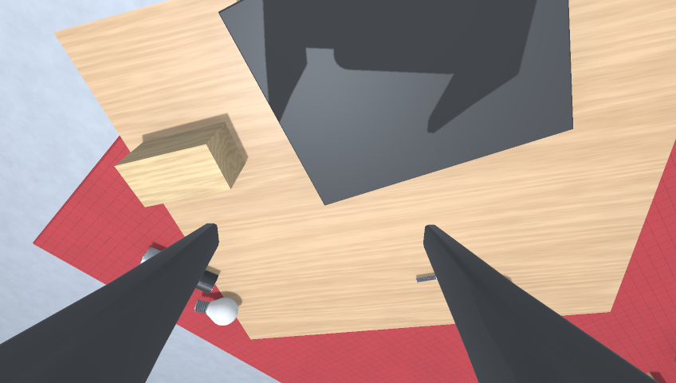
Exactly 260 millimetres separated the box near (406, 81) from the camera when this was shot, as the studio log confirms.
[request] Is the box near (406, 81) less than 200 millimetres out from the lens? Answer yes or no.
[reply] no
